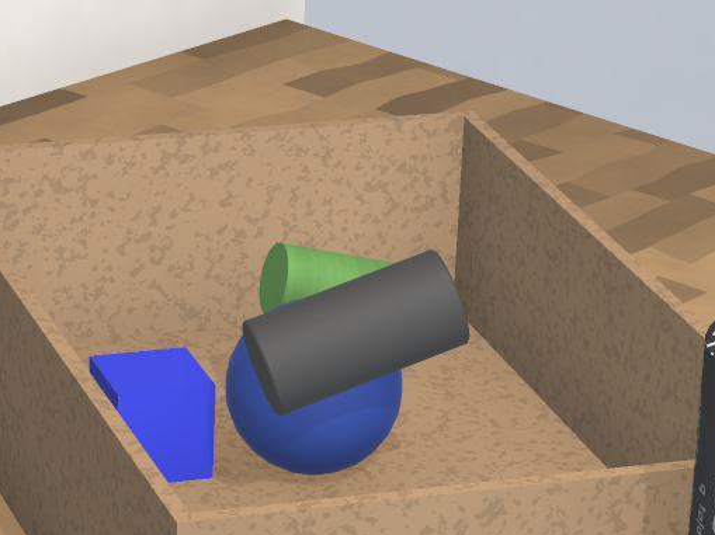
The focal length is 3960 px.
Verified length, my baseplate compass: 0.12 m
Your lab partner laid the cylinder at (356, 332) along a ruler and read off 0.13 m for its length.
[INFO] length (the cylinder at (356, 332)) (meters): 0.13
